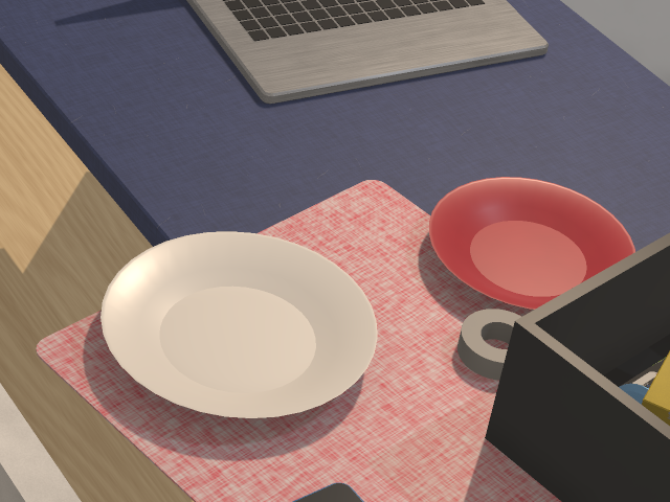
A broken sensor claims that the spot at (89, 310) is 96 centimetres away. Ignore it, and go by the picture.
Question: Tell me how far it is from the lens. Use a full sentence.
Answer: Measured from the camera, the spot at (89, 310) is 253 centimetres away.

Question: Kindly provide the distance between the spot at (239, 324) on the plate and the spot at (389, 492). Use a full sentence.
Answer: The Euclidean distance from the spot at (239, 324) on the plate to the spot at (389, 492) measures 20 centimetres.

